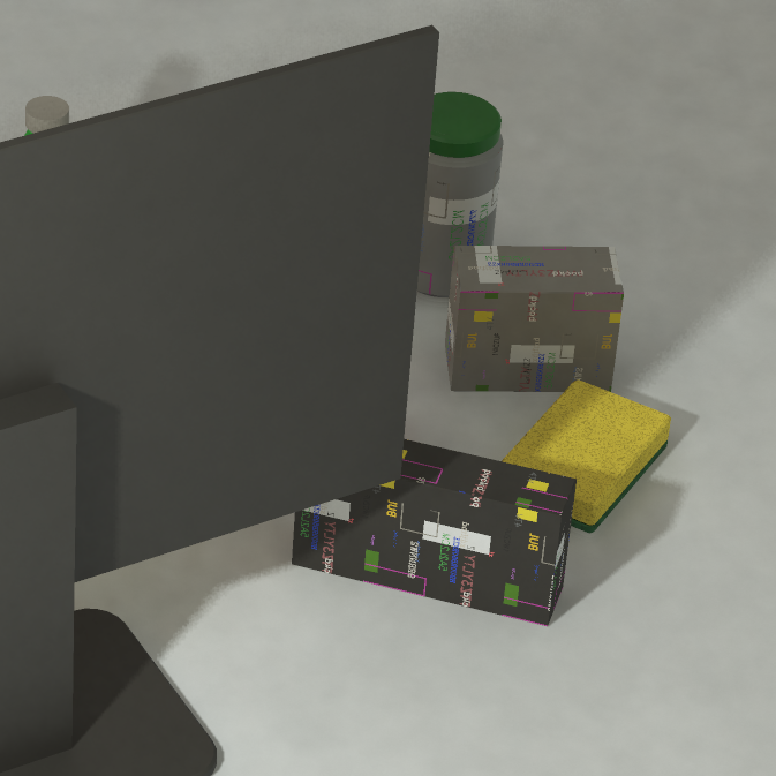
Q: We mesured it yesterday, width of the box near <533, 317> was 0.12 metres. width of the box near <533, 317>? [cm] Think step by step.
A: Physical span = 12.0 cm (as stated)
So the width is 12.0 cm.
